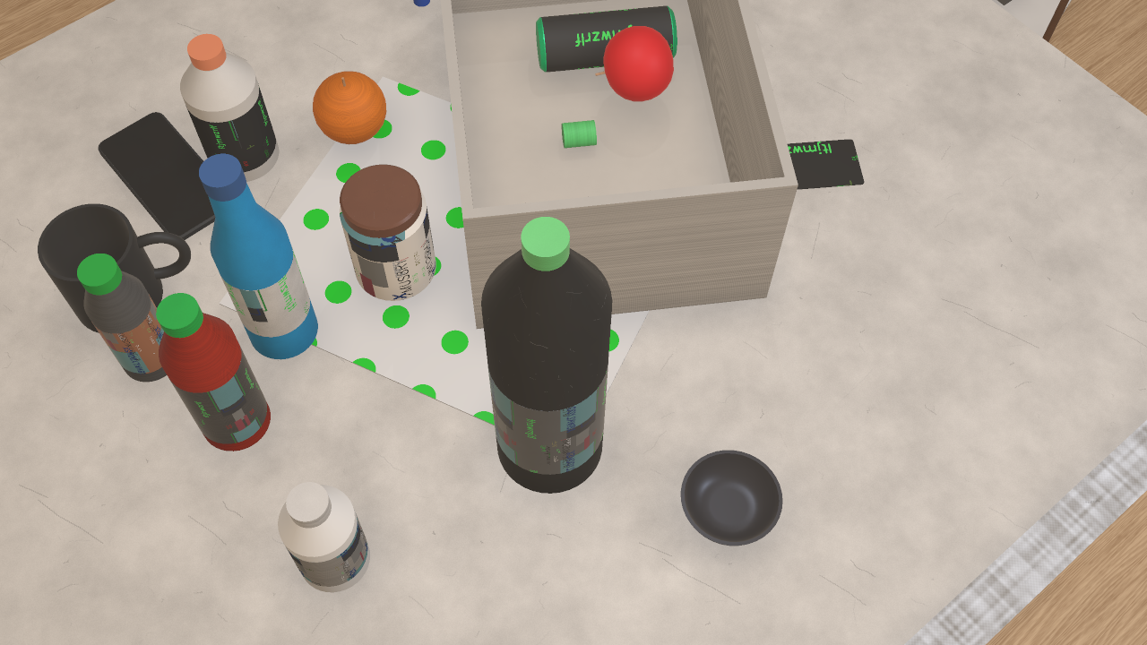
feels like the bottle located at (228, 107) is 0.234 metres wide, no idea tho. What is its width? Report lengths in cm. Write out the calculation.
Depth ≈ 108.5 cm
Endpoints: (193, 121), (261, 93)
Apparent size = √((261 − 193)² + (121 − 93)²) = 74 px
Focal length ≈ 1230 px
Actual size = depth × apparent size / focal length = 108.5 × 74 / 1230 = 6.5 cm
